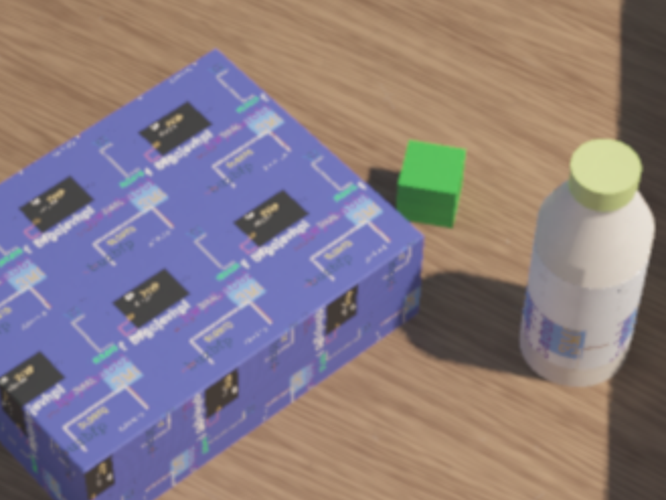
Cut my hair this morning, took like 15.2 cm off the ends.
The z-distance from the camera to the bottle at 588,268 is 101.8 cm.
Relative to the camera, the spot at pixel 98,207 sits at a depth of 107.3 cm.
